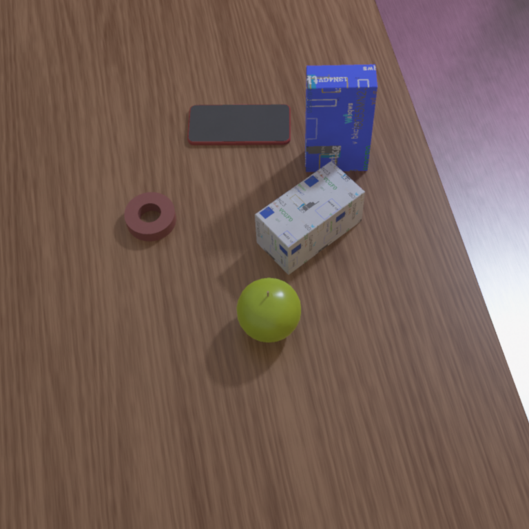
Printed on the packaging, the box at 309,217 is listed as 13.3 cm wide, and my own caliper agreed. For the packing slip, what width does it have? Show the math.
Real size ≈ 13.3 cm (as stated)
So the width is 13.3 cm.
